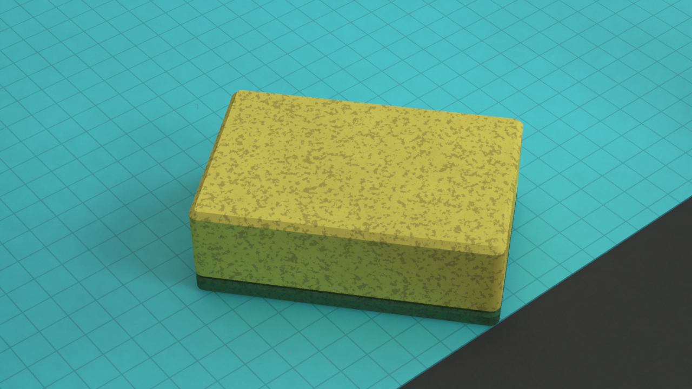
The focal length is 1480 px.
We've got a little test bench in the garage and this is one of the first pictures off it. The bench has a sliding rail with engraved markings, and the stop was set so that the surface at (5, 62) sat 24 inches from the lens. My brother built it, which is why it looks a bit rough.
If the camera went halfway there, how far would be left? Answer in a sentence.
Going by the figure you gave, it's 12 inches.
